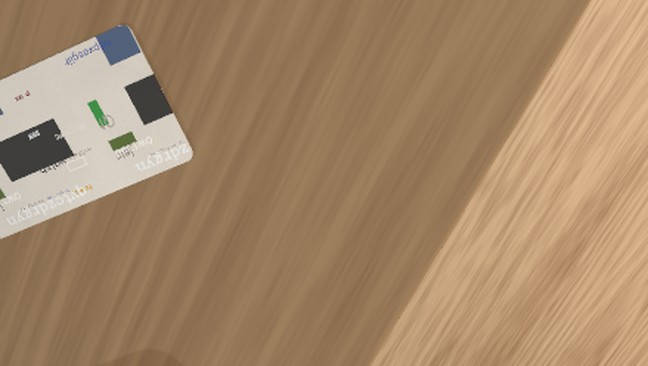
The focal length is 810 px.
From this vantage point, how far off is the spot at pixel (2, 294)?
31.7 centimetres.

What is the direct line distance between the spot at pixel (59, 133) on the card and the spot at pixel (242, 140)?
6.7 centimetres.

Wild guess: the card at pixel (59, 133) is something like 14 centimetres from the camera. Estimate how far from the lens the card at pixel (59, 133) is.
29.2 centimetres.

